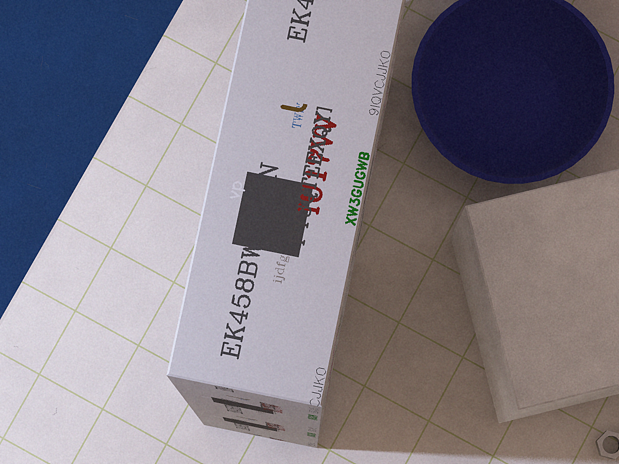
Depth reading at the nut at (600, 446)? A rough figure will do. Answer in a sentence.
Along the camera's viewing axis, the nut at (600, 446) is 104 cm out.
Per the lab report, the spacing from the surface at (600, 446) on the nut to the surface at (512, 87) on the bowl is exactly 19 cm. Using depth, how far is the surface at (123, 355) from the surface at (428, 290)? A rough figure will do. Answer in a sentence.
The vector from the surface at (123, 355) to the surface at (428, 290) has a length of 16 cm.
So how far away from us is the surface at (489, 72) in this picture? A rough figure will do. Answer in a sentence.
Seen from the camera, the surface at (489, 72) lies at a depth of 108 cm.
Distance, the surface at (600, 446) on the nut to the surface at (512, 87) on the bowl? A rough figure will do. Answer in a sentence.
A string stretched from the surface at (600, 446) on the nut to the surface at (512, 87) on the bowl would measure 19 cm.
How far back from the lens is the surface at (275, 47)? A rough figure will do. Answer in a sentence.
The range from the camera to the surface at (275, 47) is 78 cm.
